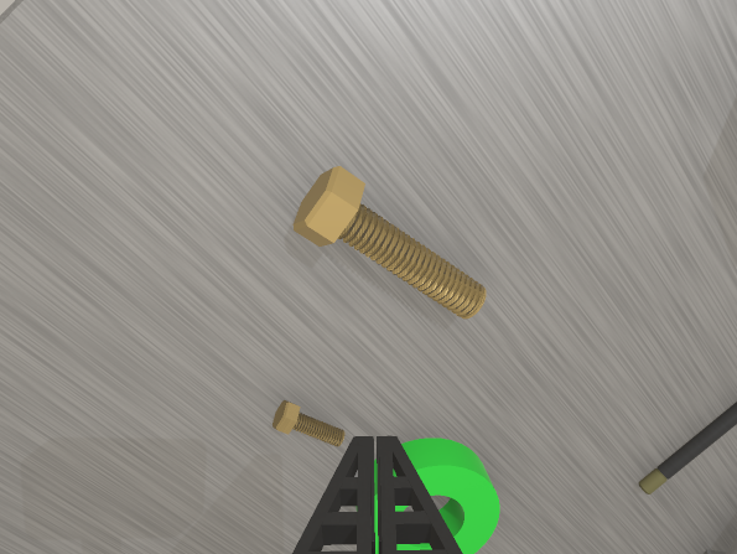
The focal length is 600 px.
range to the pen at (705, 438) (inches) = 11.7
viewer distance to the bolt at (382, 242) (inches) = 8.5
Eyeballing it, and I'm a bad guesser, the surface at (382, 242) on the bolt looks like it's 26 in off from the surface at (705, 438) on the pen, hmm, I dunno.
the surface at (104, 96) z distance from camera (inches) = 7.9
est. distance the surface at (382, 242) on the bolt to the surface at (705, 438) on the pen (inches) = 8.1
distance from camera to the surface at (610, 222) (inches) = 9.8
